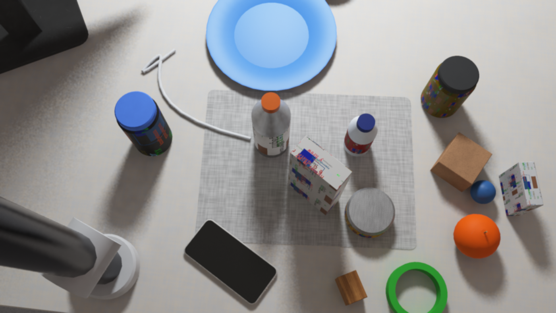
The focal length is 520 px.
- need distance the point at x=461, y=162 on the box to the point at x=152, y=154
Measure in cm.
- ~55.3 cm
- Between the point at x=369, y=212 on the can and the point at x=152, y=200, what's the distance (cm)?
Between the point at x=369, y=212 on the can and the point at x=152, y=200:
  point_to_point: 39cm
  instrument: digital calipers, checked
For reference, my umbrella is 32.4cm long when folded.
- 39 cm
